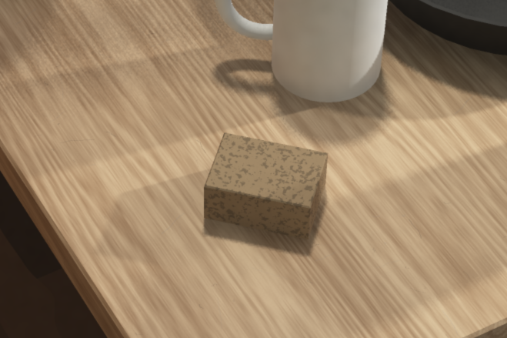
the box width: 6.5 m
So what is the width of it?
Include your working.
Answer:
6.5 m can't be right, so I'll go by the picture.
Distance from the camera: about 100.9 cm
Edges: (209, 173), (321, 197)
Size in the image = sqrt((321 - 209)^2 + (197 - 173)^2) = 115 px
Focal length: about 1770 px
True size = distance from the camera * size in the image / focal length = 100.9 * 115 / 1770 = 6.6 cm
